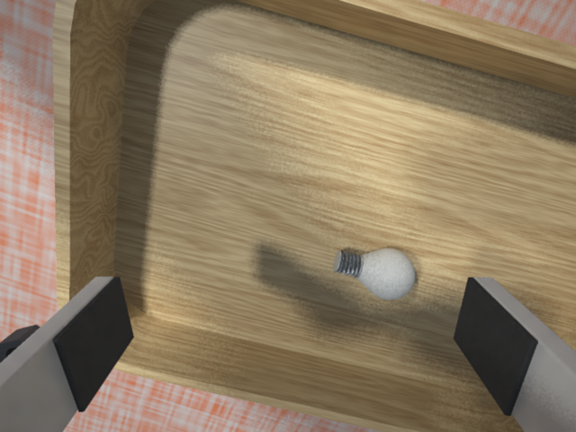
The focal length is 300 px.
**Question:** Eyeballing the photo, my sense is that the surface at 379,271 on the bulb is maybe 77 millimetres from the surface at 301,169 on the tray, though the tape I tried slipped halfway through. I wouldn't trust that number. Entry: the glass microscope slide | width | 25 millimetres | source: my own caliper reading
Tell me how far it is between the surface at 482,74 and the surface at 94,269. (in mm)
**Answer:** Just about 204 millimetres.

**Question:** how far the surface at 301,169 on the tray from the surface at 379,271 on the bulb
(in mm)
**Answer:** Just about 61 millimetres.

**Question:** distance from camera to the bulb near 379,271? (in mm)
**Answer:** It's 141 millimetres away.

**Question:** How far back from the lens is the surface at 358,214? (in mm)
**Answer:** I'd say 155 millimetres.

